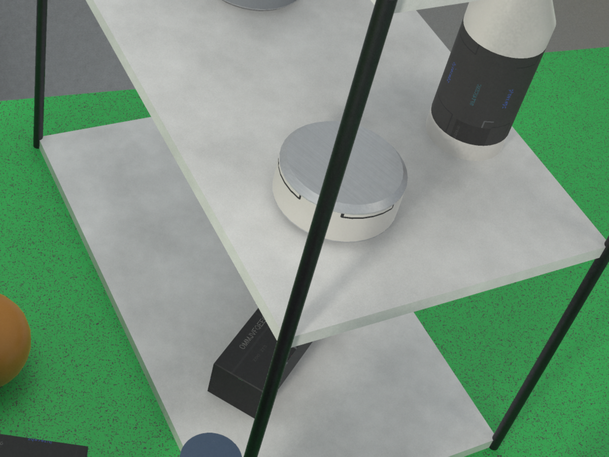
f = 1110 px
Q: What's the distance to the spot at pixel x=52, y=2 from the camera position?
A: Maybe 2535 mm.
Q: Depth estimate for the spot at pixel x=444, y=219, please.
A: About 751 mm from the camera.
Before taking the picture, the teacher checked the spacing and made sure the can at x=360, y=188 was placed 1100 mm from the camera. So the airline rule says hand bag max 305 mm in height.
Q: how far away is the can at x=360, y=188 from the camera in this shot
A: Depth: 1100 mm.
